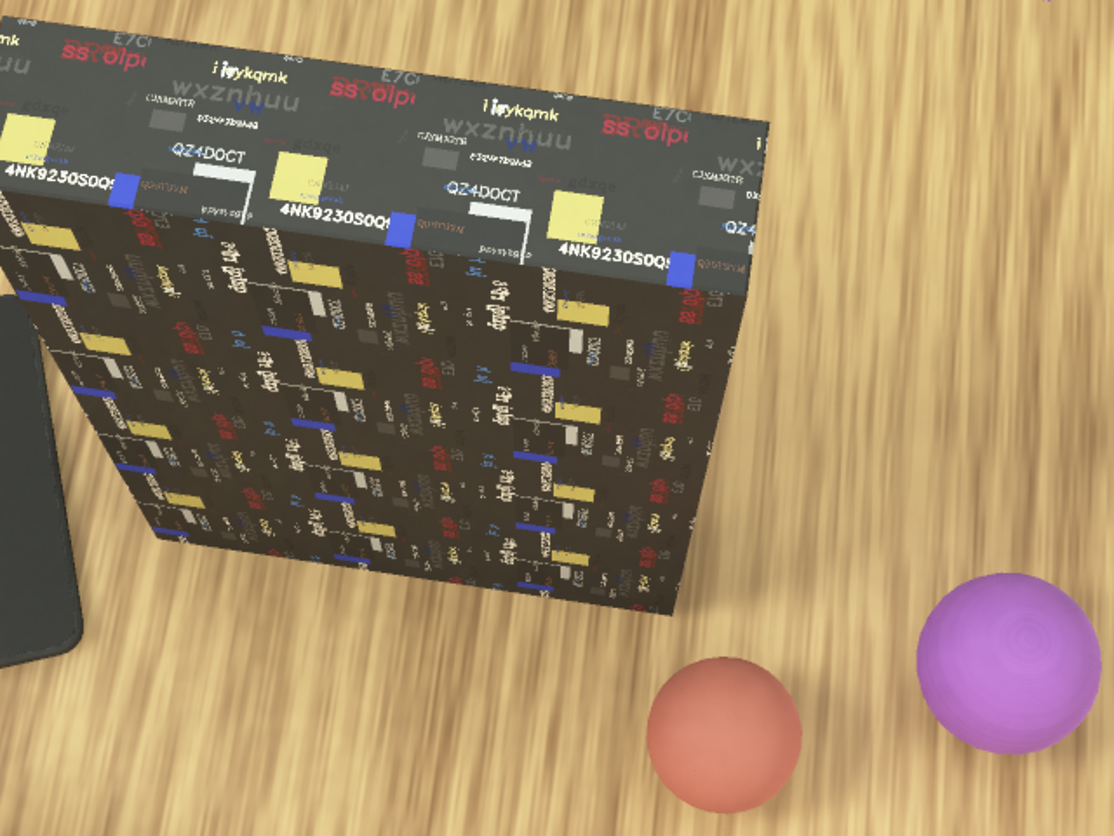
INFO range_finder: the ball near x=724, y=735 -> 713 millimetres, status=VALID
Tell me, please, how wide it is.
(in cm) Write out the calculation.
Depth ≈ 71.3 cm (your figure)
Edge pixels: (646, 734), (801, 734)
Span in pixels = 801 − 646 = 155 px
Focal length ≈ 1980 px
Actual span = depth × span in pixels / focal length = 71.3 × 155 / 1980 = 5.6 cm
